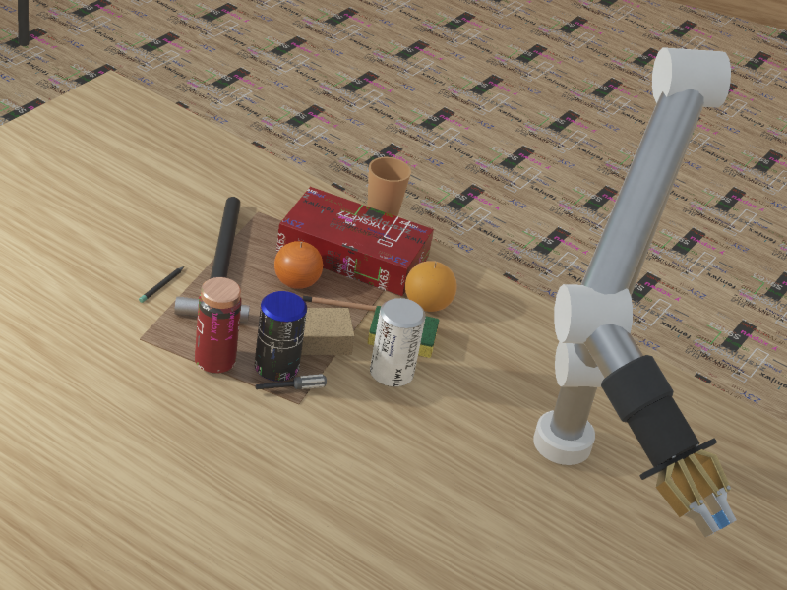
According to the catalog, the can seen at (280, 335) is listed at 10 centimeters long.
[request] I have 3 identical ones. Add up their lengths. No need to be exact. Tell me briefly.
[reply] That comes to 30 centimeters.
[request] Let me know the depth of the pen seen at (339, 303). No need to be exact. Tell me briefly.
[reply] The camera sees the pen seen at (339, 303) at a depth of 175 centimeters.
